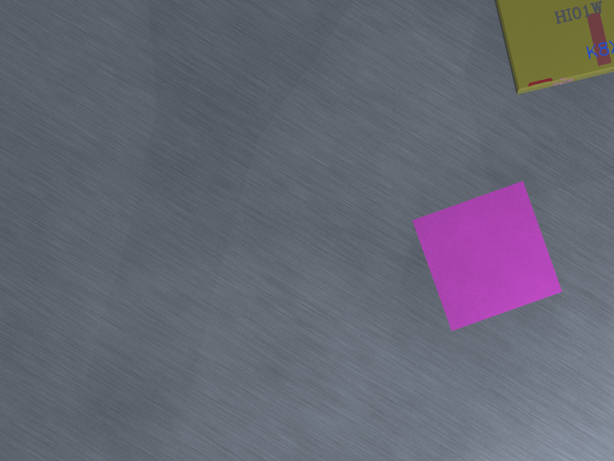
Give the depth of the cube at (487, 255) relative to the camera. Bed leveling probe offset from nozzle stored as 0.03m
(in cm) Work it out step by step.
Actual size ≈ 4.1 cm
Endpoints: (432, 275), (542, 236)
Size in pixels = √((542 - 432)² + (275 - 236)²) = 117 px
Focal length ≈ 2930 px
Distance = focal length · actual size / size in pixels = 2930 · 4.1 / 117 = 102.7 cm
